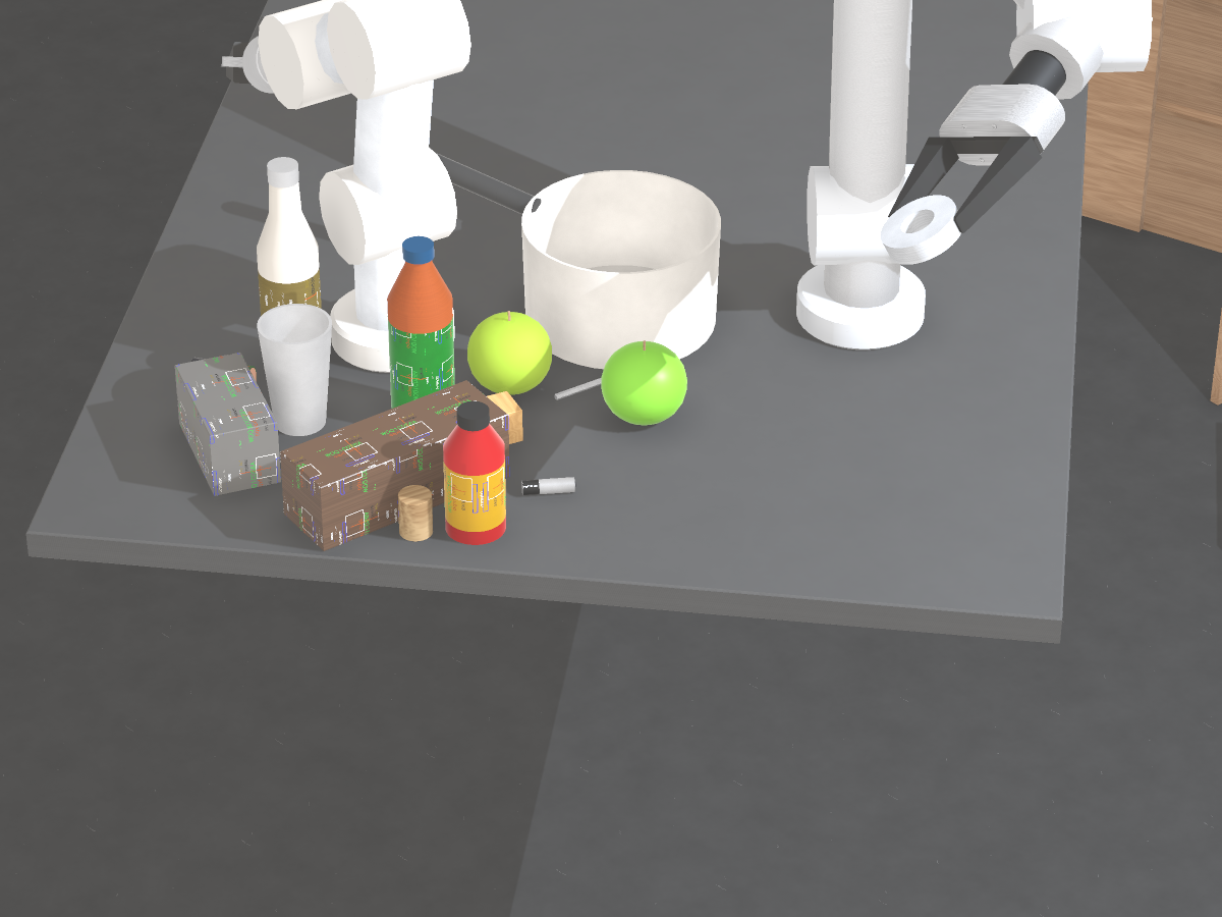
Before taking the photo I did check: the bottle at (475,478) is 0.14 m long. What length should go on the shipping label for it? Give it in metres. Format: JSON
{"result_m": 0.14}
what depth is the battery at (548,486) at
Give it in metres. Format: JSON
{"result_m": 3.36}
